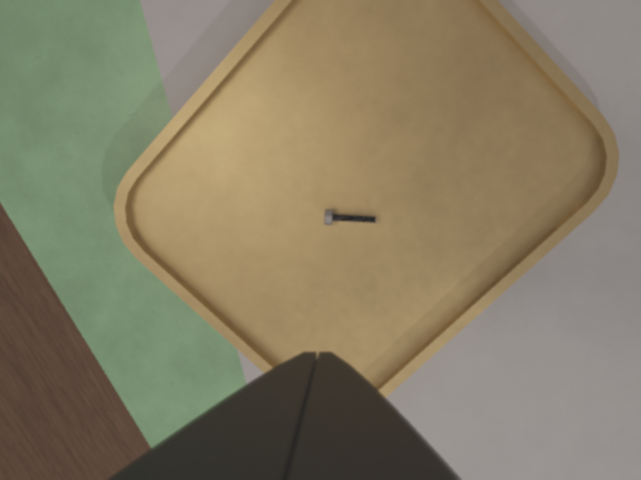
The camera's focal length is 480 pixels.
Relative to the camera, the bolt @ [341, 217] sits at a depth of 32cm.
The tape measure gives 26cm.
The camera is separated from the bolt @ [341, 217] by 26cm.
